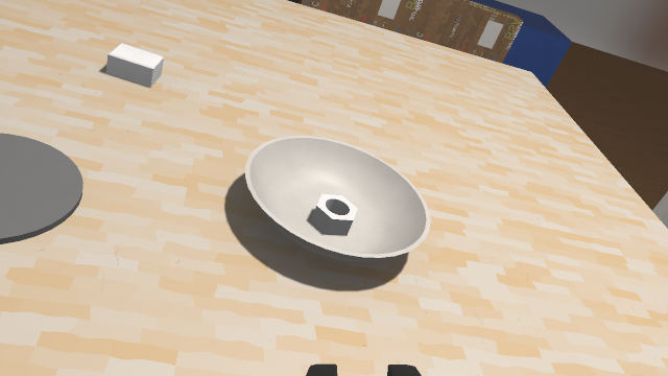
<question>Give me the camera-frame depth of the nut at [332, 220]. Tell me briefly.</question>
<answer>Looks like 35.7 centimeters.</answer>
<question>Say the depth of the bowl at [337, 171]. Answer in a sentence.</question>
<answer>Its depth is about 41.6 centimeters.</answer>
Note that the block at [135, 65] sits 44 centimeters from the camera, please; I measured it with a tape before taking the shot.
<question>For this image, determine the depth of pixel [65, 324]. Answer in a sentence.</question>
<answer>That's 25.7 centimeters.</answer>
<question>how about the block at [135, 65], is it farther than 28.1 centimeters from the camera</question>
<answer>yes</answer>
